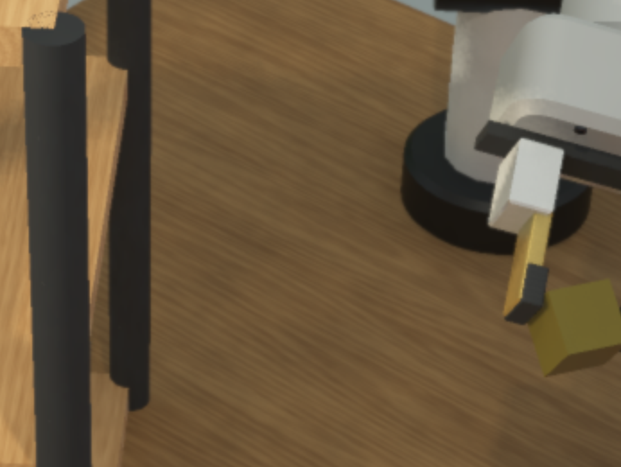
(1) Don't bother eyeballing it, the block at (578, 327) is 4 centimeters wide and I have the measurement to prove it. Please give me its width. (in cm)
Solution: 4 cm
